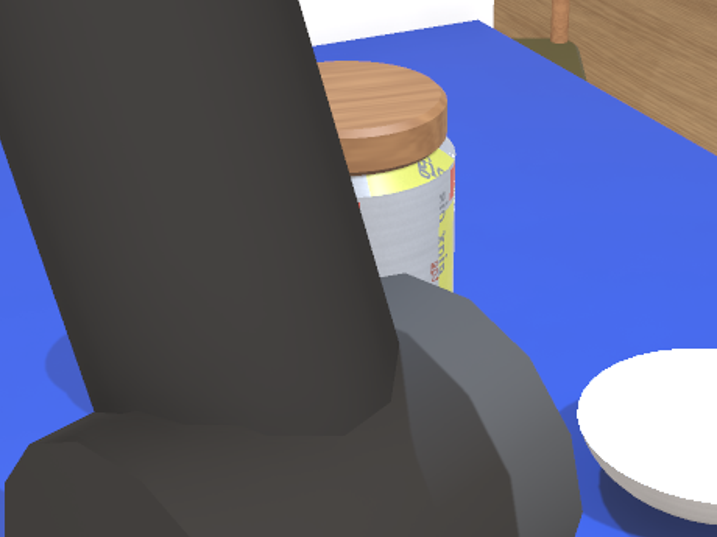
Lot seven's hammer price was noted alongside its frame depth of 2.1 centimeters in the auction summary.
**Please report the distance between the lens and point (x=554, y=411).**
Approximately 35 centimeters.

